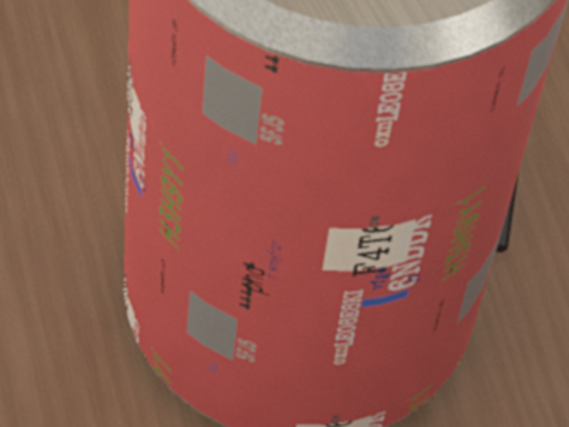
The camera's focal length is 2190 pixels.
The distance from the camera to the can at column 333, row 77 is 29.9cm.
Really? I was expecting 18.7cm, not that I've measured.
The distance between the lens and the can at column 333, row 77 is 29.9cm.
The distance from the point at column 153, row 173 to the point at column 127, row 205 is 3cm.
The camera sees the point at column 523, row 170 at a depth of 43.3cm.
